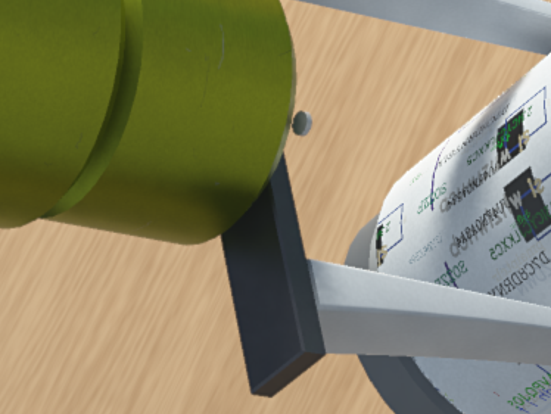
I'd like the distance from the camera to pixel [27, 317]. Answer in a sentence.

Pixel [27, 317] is at a depth of 177.9 centimetres.

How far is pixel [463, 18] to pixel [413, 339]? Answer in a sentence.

The straight-line distance between pixel [463, 18] and pixel [413, 339] is 9.4 centimetres.

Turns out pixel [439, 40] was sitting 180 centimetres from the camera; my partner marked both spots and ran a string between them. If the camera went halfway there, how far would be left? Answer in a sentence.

That comes to 90 centimetres.

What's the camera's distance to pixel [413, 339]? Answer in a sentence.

In camera coordinates, pixel [413, 339] has a depth of 60.7 centimetres.

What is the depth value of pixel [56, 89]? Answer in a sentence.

Pixel [56, 89] has a depth from the camera of 54.9 centimetres.

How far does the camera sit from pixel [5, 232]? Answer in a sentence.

The camera is separated from pixel [5, 232] by 177.8 centimetres.

